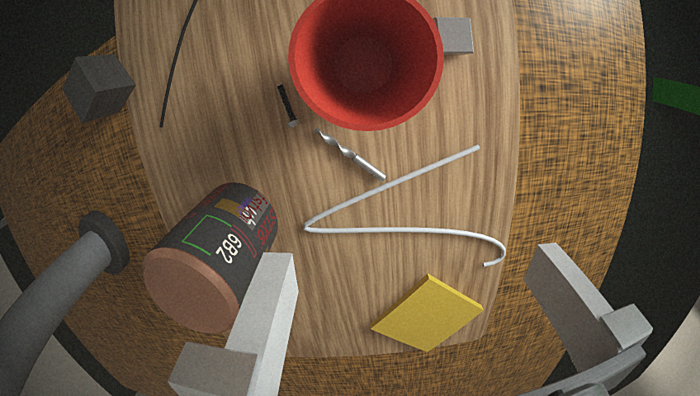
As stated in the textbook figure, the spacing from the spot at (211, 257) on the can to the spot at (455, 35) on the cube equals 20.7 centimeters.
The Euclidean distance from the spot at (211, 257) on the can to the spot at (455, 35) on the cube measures 20.7 centimeters.
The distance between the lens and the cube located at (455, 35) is 15.4 centimeters.
